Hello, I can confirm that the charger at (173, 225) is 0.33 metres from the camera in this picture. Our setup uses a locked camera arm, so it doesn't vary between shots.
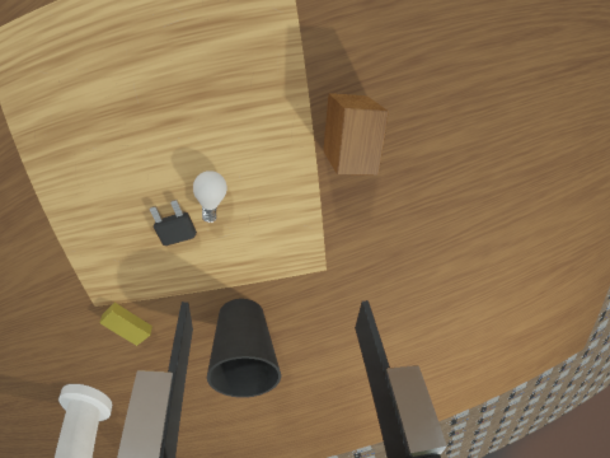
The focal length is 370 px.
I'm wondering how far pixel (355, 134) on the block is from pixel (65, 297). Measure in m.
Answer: I get 0.37 metres.
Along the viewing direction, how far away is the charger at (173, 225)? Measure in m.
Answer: That's given as 0.33 metres.
